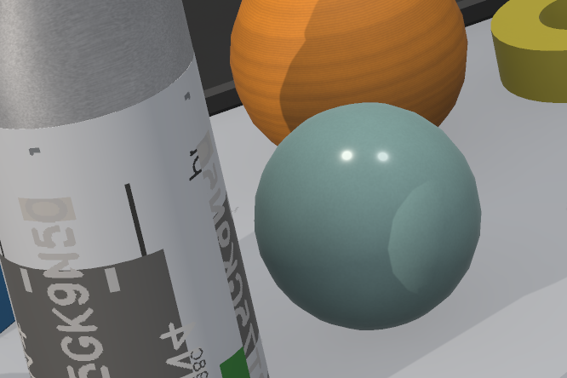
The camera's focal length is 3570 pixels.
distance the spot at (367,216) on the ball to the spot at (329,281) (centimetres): 2.3
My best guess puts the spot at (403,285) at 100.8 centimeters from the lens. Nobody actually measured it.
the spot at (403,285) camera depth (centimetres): 102.3
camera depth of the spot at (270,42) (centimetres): 113
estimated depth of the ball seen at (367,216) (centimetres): 101.4
